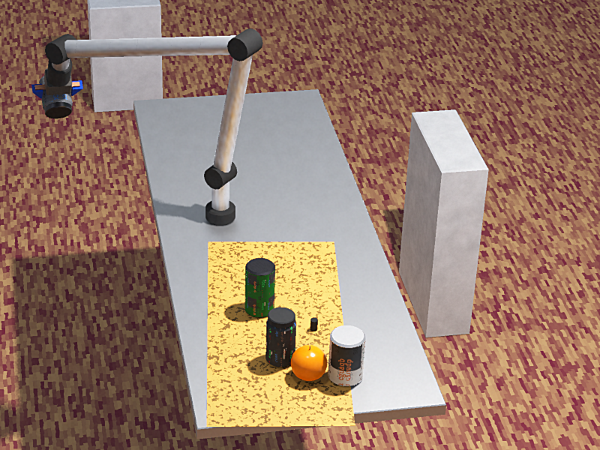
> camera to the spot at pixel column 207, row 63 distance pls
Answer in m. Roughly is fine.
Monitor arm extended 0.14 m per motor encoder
It's 6.1 m away.
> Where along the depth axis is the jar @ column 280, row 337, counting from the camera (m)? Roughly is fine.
Roughly 3.2 m from the viewpoint.
